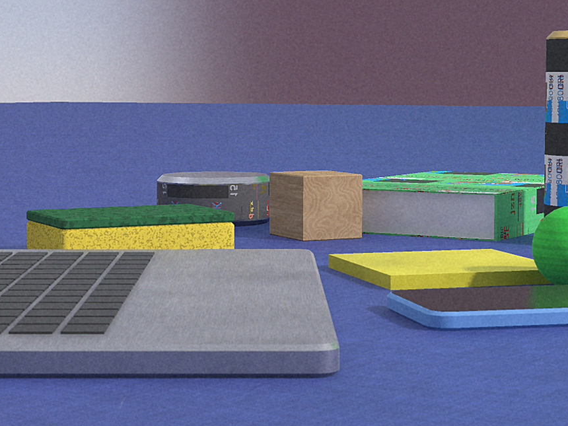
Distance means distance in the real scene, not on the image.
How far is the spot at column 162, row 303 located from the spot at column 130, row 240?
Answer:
258 mm
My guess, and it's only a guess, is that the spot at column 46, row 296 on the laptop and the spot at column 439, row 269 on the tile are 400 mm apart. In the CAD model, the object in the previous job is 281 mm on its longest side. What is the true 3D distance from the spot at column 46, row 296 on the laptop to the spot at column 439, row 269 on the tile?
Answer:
229 mm
